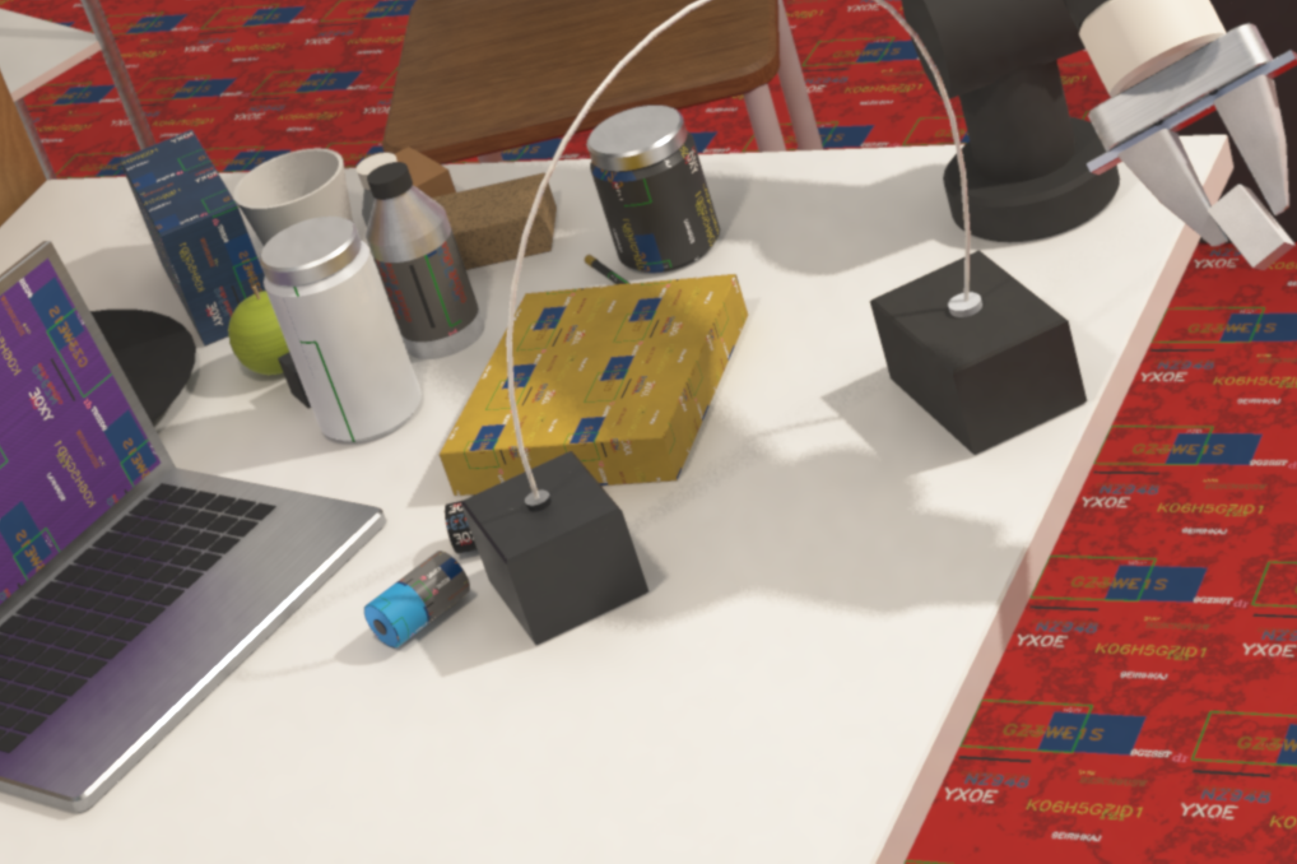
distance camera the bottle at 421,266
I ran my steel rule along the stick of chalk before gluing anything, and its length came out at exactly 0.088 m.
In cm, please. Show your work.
Real size ≈ 14.6 cm
Endpoints: (384, 164), (452, 355)
Size in the image = √((452 − 384)² + (355 − 164)²) = 203 px
Focal length ≈ 3120 px
Depth = focal length × real size ÷ size in the image = 3120 × 14.6 ÷ 203 = 224.4 cm
